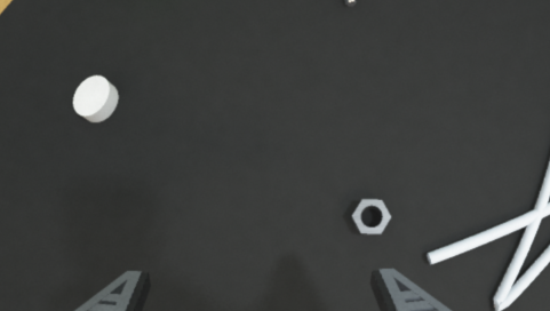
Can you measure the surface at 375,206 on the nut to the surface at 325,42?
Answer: Close to 3.9 inches.
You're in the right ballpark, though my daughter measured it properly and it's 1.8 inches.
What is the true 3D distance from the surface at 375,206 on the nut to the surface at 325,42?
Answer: It's 1.8 inches, as stated.
